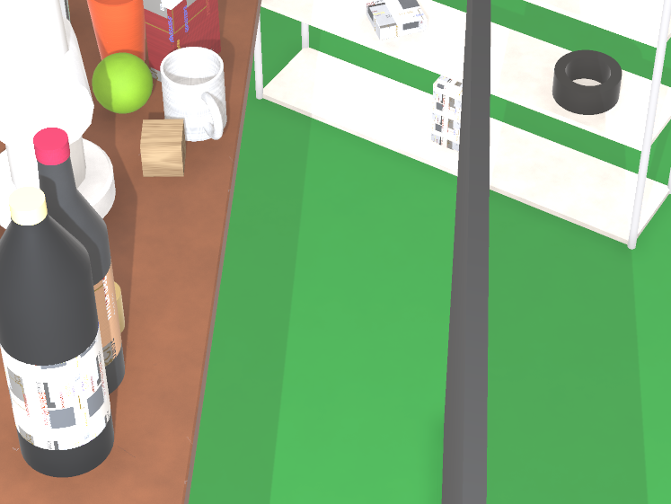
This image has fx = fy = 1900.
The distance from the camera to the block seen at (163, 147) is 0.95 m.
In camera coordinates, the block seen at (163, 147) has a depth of 0.95 m.
